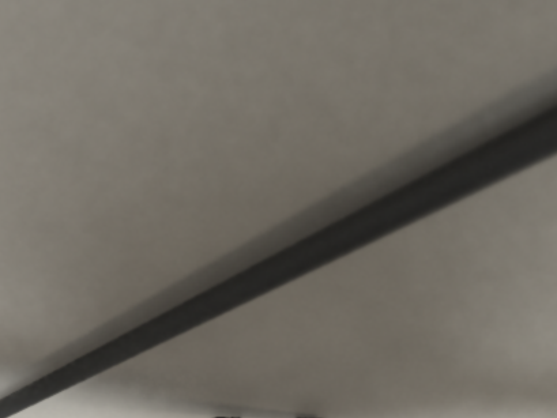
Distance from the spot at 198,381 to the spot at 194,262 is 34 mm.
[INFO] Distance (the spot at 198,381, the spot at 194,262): 34 mm
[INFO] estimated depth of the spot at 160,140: 57 mm
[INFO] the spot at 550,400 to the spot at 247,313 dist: 40 mm
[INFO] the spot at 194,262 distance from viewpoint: 73 mm
